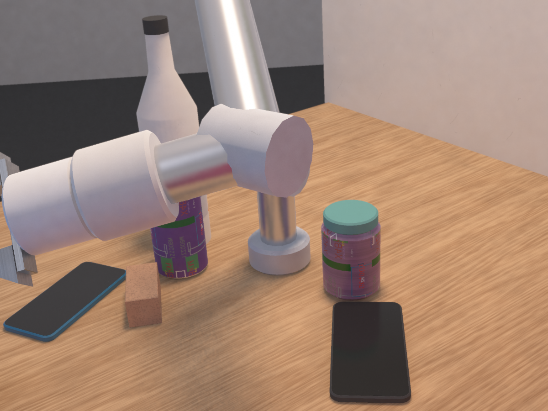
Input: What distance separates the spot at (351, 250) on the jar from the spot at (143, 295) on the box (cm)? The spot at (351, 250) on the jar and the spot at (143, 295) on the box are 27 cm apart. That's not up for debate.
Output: 27
